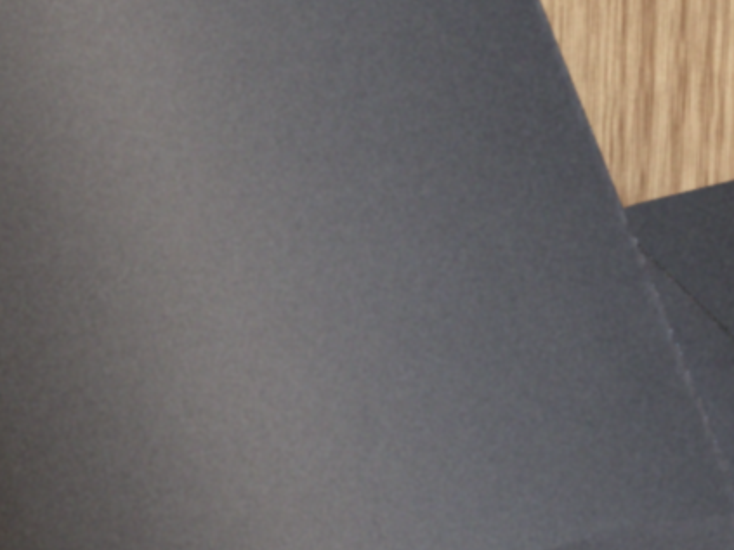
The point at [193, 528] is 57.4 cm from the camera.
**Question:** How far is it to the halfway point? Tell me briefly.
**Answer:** That comes to 28.7 cm.

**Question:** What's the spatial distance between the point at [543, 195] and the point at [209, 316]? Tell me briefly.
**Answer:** It comes to 4 cm.

